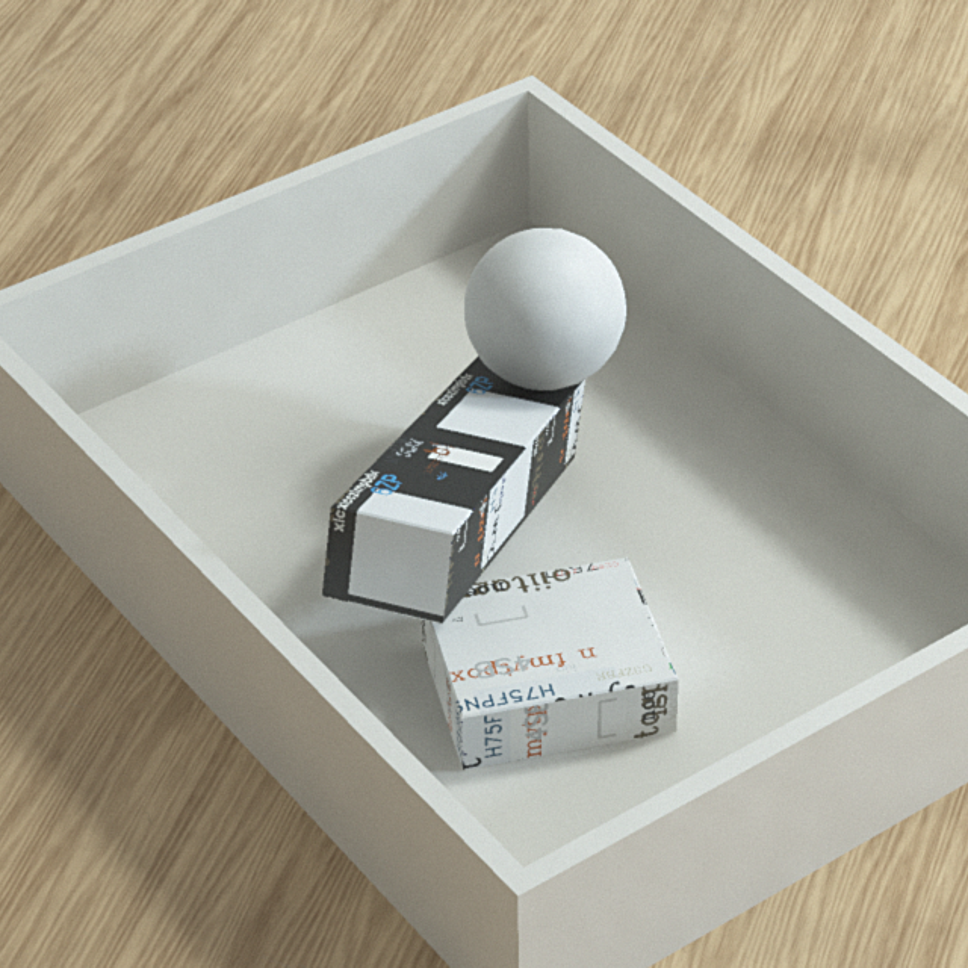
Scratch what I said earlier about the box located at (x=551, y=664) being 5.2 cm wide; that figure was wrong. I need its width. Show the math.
Depth ≈ 114.7 cm
Edges: (434, 683), (661, 641)
Span in the image = √((661 - 434)² + (683 - 641)²) = 231 px
Focal length ≈ 3000 px
Real span = depth · span in the image / focal length = 114.7 · 231 / 3000 = 8.8 cm
